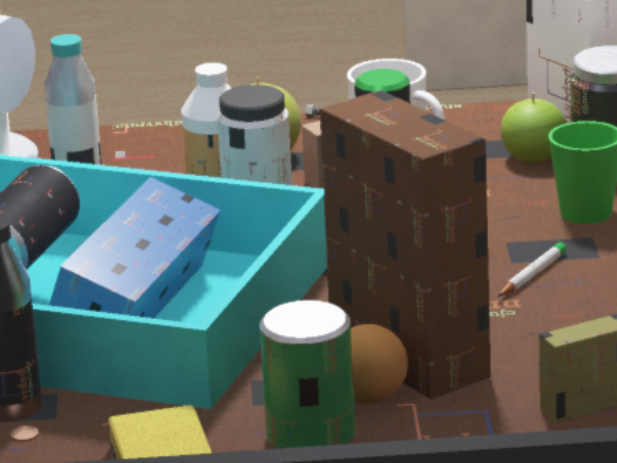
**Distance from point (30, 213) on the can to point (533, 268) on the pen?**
Approx. 0.46 metres

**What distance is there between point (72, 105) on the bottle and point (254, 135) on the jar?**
Approx. 0.22 metres

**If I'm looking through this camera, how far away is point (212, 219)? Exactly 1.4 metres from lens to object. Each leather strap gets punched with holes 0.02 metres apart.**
1.4 metres

